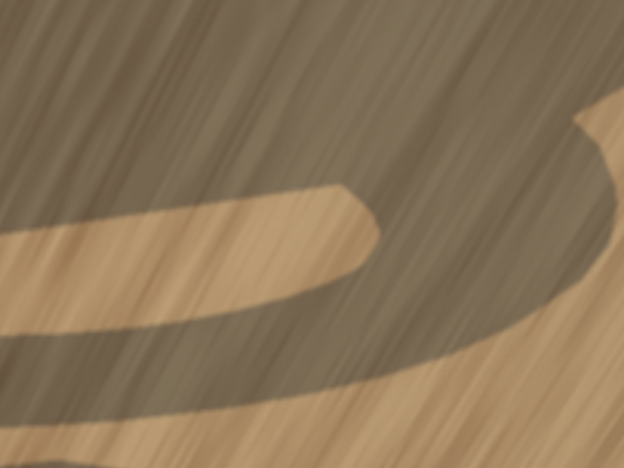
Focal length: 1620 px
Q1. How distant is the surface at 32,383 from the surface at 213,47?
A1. Approx. 0.043 m

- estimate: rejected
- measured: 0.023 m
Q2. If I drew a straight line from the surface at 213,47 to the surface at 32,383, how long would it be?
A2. 0.023 m

